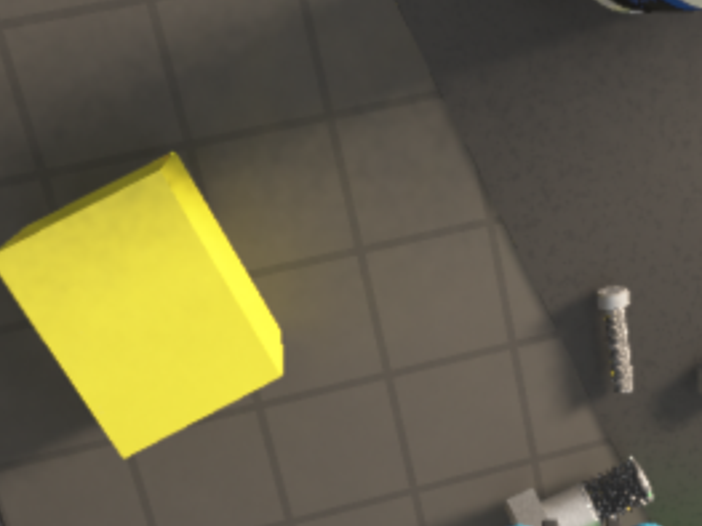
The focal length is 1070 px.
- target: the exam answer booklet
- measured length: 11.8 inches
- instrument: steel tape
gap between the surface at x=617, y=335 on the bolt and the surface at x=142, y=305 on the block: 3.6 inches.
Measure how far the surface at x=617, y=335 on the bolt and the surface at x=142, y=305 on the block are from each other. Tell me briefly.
3.6 inches, going by the figure you gave.
